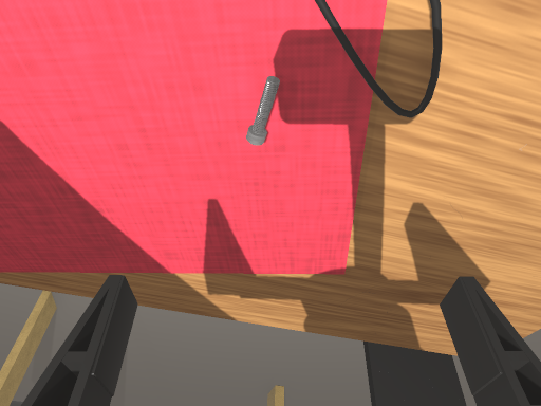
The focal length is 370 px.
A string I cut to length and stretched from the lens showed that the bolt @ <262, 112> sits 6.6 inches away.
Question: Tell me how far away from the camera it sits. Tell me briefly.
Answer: Relative to the camera, the bolt @ <262, 112> sits at a depth of 6.6 inches.

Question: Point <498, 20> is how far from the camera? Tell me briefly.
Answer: The range from the camera to point <498, 20> is 5.7 inches.

